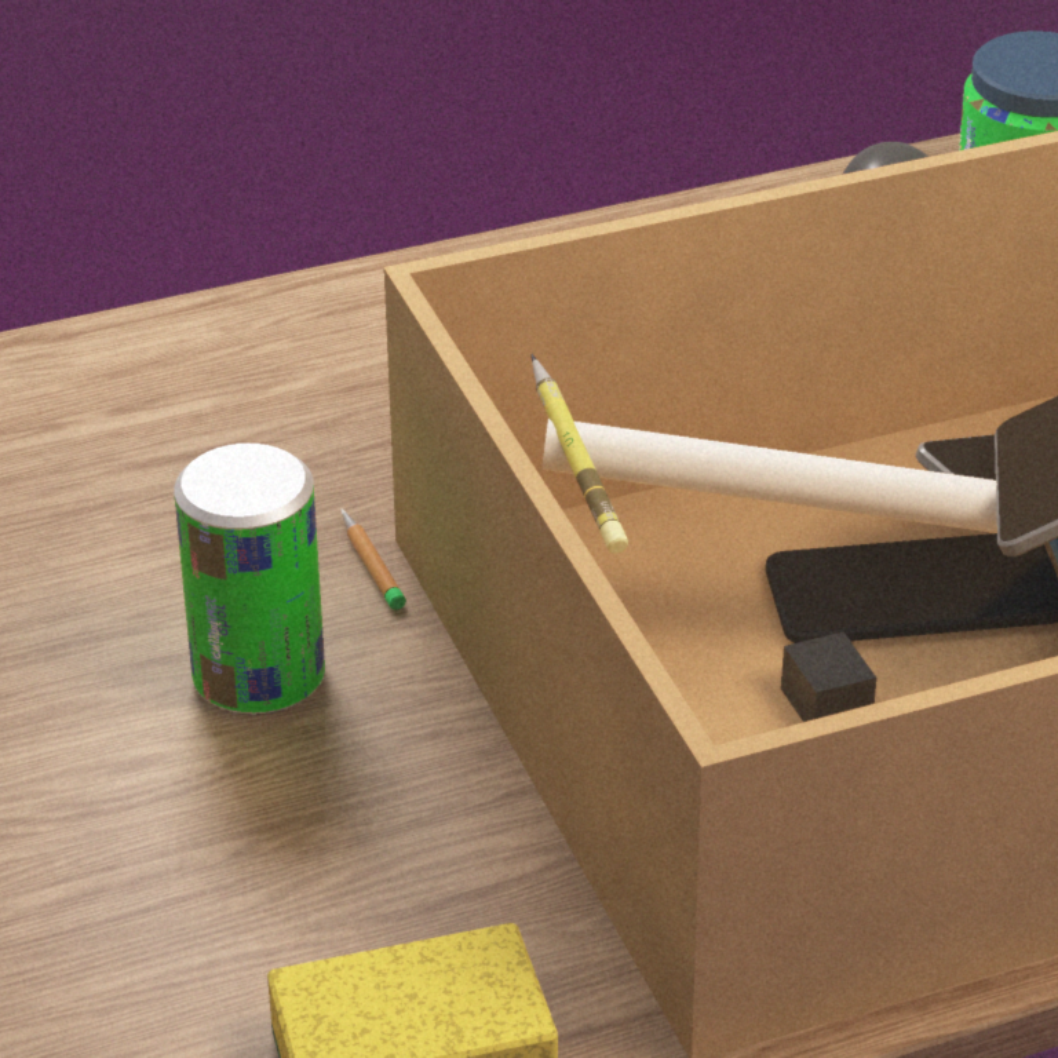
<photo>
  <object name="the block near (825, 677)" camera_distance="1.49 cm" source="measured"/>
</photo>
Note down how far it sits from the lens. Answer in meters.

1.49 cm can't be right. It looks like about 1.49 m.

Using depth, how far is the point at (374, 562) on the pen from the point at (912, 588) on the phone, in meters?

0.28 m

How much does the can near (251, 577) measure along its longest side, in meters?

0.13 m

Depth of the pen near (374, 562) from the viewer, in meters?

1.6 m

